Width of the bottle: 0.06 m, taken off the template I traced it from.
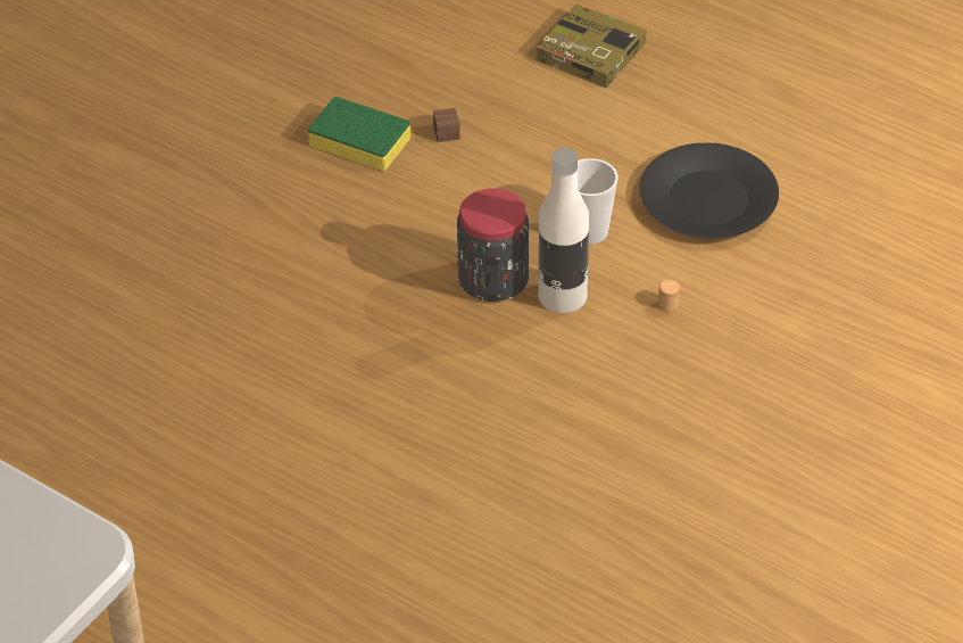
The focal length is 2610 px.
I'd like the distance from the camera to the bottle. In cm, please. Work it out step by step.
Physical size = 6.0 cm (given)
Opposite edges: (539, 230), (588, 230)
Apparent size = 588 - 539 = 49 px
Distance = focal length * physical size / apparent size = 2610 * 6.0 / 49 = 319.6 cm
